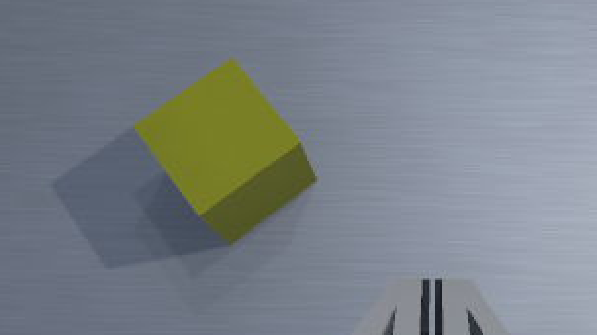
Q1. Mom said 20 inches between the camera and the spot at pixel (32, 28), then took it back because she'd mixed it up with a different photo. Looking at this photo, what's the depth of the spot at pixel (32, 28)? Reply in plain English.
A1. It's about 10 inches away.

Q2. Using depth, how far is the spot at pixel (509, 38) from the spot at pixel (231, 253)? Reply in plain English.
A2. About 4 inches apart.

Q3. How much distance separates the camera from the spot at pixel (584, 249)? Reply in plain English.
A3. Its depth is about 8 inches.

